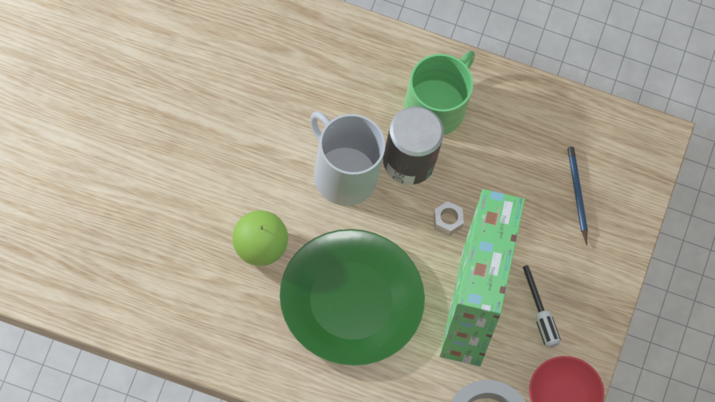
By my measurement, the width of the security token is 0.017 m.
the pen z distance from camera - 3.89 m.
